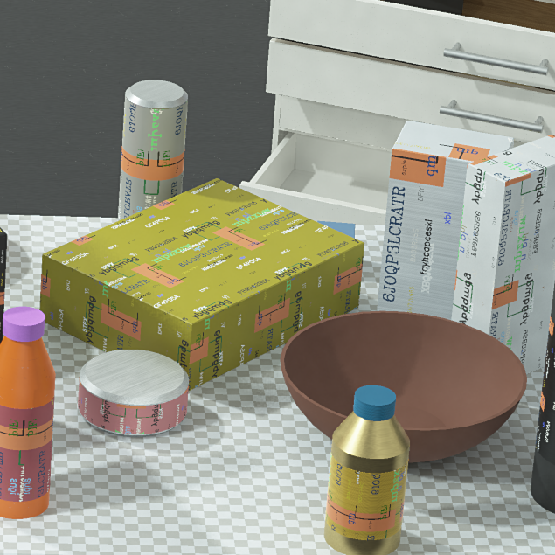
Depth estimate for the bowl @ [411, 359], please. 9.4 ft
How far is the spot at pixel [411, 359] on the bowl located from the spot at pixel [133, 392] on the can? 0.8 ft
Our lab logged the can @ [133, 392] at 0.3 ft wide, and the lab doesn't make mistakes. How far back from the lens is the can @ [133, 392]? 10 ft
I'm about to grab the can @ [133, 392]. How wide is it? 0.3 ft
